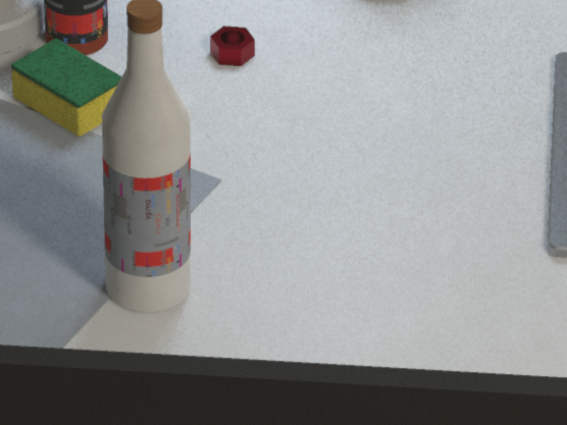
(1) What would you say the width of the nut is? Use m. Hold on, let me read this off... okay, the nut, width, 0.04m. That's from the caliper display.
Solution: 0.04m
